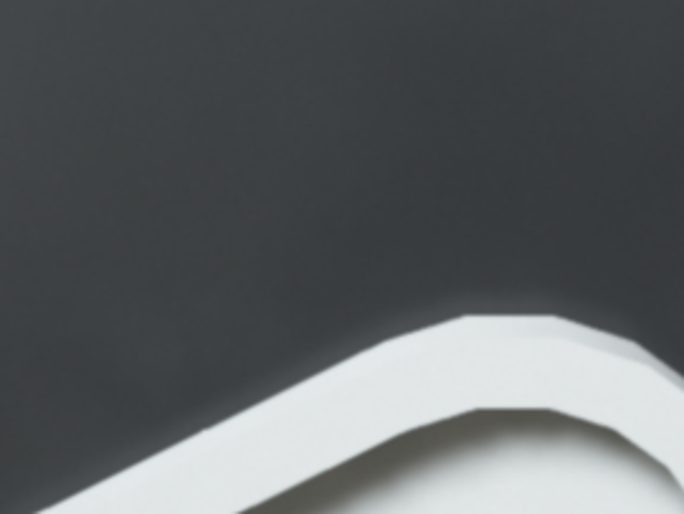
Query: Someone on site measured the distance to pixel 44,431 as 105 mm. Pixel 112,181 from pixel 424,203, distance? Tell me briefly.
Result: 25 mm
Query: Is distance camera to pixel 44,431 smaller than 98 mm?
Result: No
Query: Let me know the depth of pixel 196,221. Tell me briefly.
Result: Depth: 101 mm.
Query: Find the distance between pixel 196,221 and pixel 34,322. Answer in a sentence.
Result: It comes to 16 mm.
